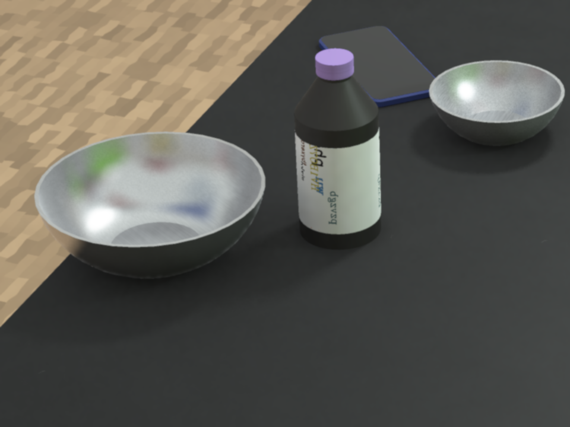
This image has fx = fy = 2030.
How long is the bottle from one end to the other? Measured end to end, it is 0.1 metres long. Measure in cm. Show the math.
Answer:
Actual size = 10.0 cm (from the question)
So the length is 10.0 cm.
